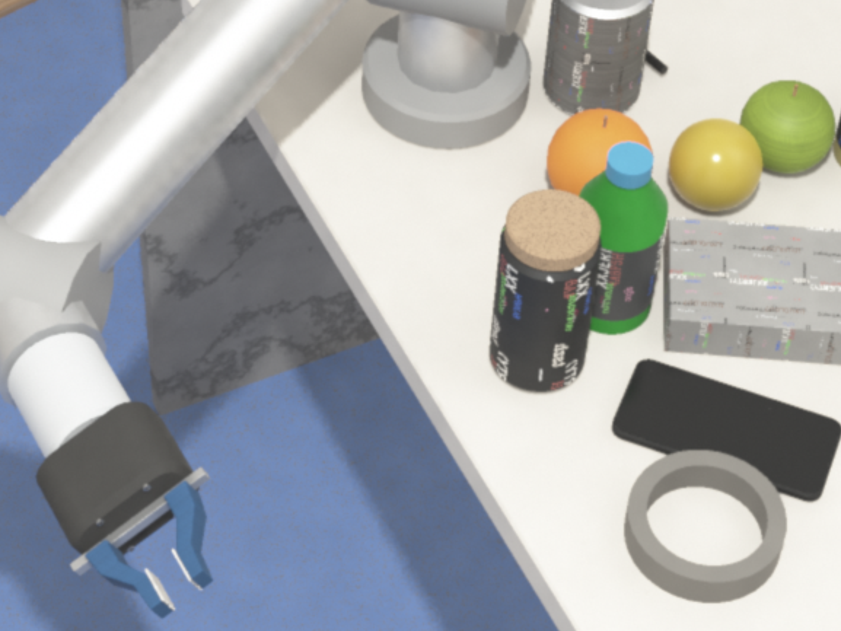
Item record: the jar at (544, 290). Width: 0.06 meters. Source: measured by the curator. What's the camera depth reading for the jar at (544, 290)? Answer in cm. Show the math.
Actual span = 6.0 cm (as stated)
Edges: (495, 284), (594, 296)
Apparent span = √((594 − 495)² + (296 − 284)²) = 100 px
Focal length ≈ 2250 px
Distance from the camera = focal length × actual span / apparent span = 2250 × 6.0 / 100 = 135.0 cm
